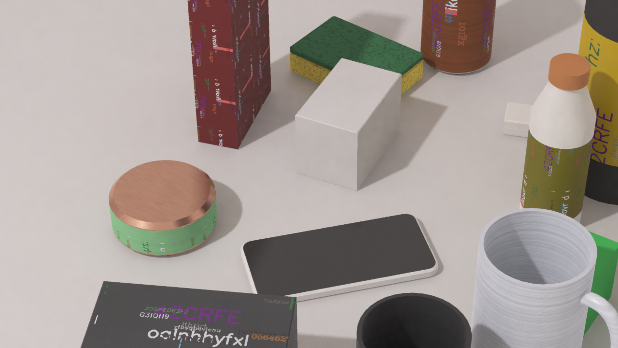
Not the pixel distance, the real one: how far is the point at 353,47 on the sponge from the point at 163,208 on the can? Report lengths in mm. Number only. 278
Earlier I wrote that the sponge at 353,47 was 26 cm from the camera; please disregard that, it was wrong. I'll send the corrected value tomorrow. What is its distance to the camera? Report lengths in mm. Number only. 1262
